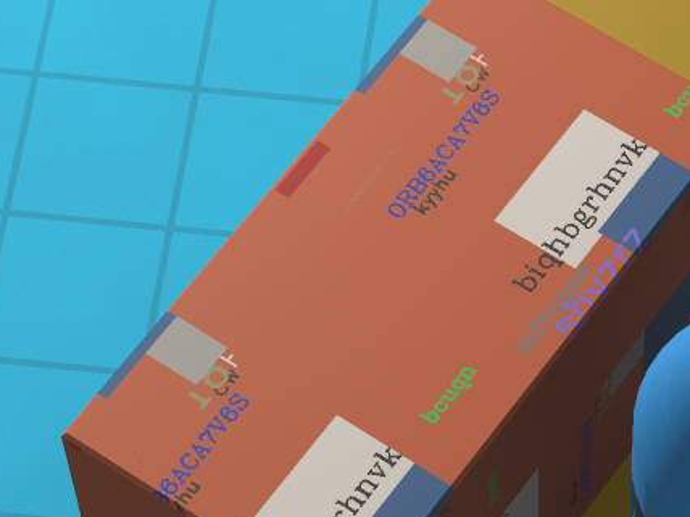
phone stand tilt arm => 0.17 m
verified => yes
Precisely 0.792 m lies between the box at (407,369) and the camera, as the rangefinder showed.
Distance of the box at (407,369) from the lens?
0.792 m
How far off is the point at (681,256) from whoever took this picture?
Approximately 0.835 m
